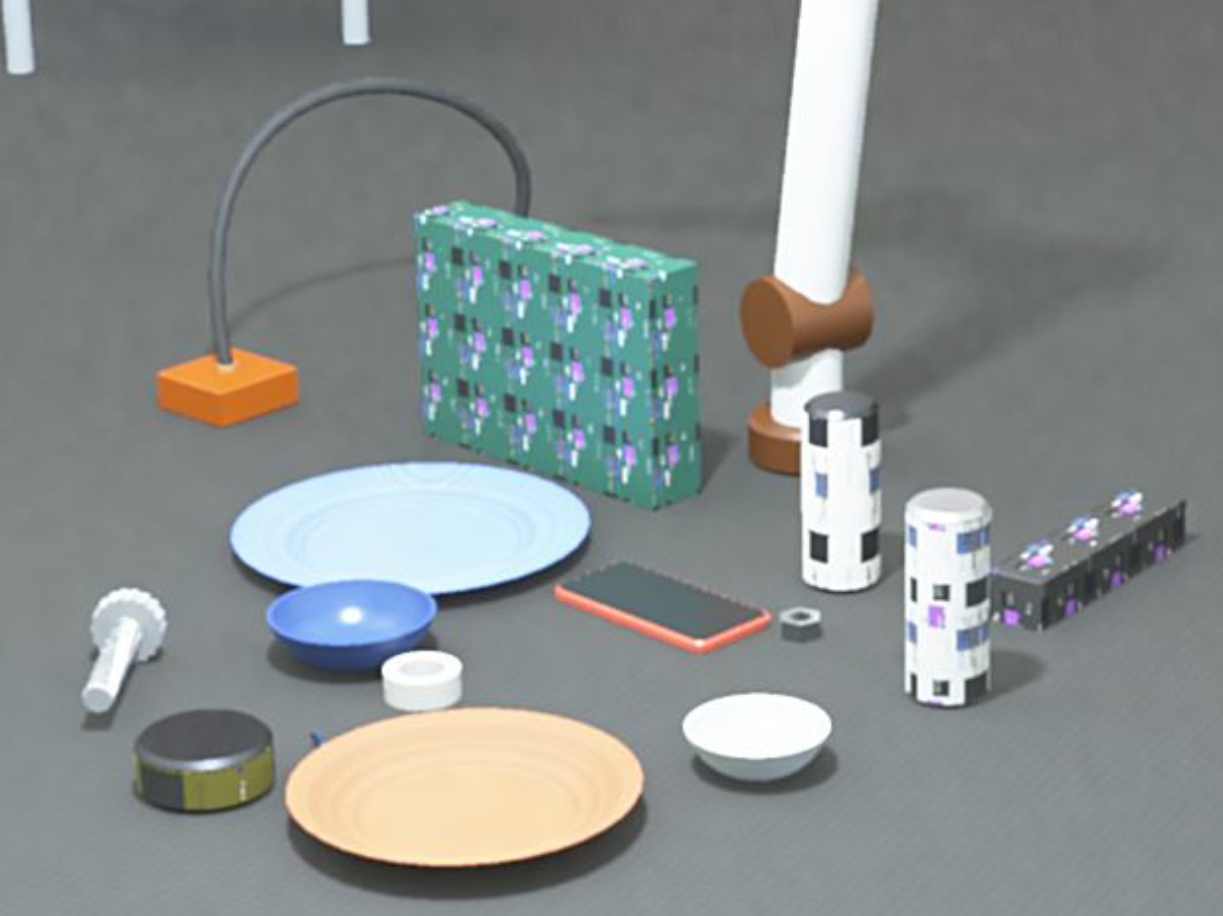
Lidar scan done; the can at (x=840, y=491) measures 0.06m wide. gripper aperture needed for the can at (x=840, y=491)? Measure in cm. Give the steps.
True span = 6.0 cm, as given
There's nothing to calculate: the width is 6.0 cm.
